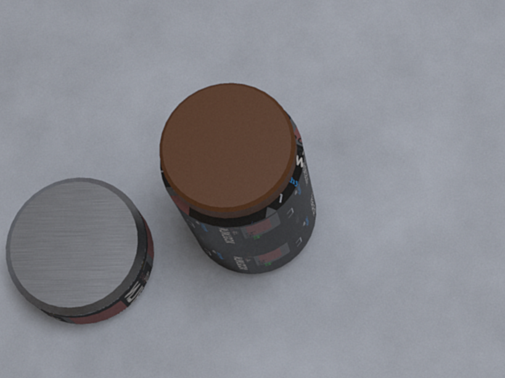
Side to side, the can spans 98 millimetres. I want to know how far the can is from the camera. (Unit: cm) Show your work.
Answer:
Actual span ≈ 9.8 cm (given)
Edge pixels: (28, 199), (131, 302)
Apparent span = √((131 − 28)² + (302 − 199)²) = 146 px
Focal length ≈ 1210 px
Depth = focal length × actual span / apparent span = 1210 × 9.8 / 146 = 81.2 cm
